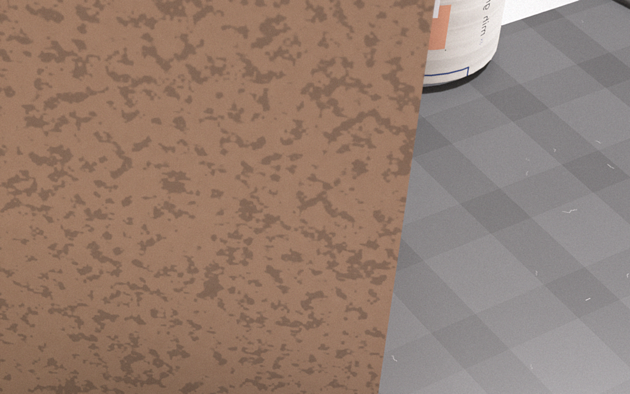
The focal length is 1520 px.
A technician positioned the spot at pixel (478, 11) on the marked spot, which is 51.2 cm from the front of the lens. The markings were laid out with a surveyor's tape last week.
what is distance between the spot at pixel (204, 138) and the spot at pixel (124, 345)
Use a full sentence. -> The 3D distance between the spot at pixel (204, 138) and the spot at pixel (124, 345) comes to 6.3 cm.
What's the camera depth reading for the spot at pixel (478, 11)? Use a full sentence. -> The z-distance from the camera to the spot at pixel (478, 11) is 51.2 cm.
